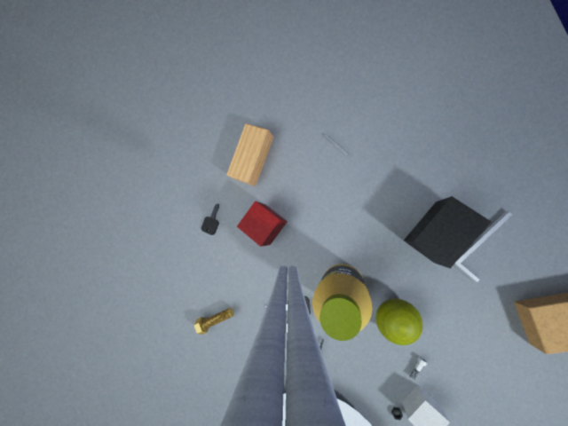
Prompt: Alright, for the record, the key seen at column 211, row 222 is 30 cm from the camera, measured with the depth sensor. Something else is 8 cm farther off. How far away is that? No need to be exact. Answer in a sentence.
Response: It works out to 38 cm.

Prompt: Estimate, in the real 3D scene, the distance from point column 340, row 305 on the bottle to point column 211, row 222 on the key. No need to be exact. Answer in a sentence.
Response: From point column 340, row 305 on the bottle to point column 211, row 222 on the key it is 20 cm.

